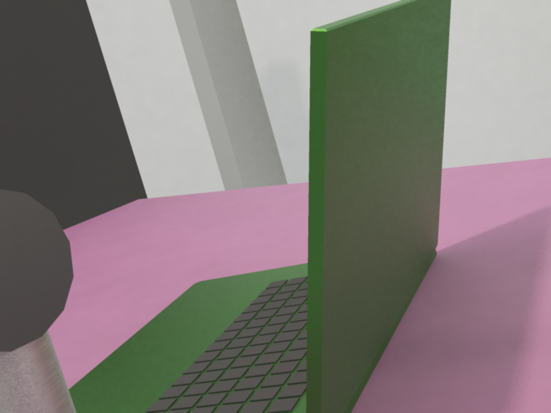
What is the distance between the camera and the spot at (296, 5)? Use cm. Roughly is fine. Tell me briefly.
The z-distance from the camera to the spot at (296, 5) is 337 centimetres.

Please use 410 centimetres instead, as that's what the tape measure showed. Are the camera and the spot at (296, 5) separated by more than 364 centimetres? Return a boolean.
True

